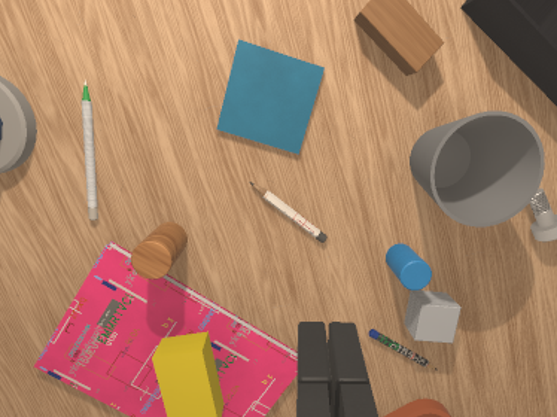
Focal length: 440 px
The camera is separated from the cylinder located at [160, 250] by 14.3 inches.
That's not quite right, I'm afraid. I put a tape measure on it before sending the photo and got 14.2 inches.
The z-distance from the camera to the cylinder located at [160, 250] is 14.2 inches.
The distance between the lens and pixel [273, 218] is 16.8 inches.
